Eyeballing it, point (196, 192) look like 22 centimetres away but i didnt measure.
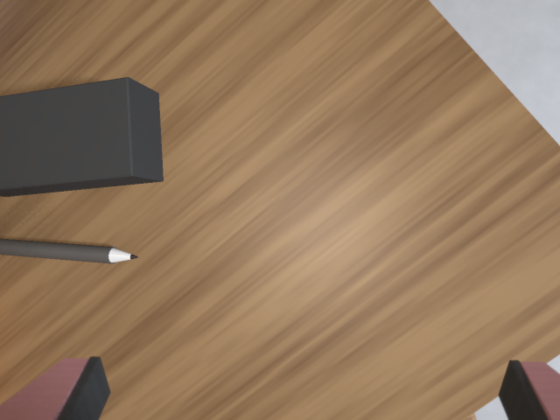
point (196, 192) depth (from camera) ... 25.9 centimetres
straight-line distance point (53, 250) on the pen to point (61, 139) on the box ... 6.6 centimetres
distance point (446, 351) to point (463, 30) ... 104.5 centimetres
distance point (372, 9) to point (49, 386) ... 22.2 centimetres
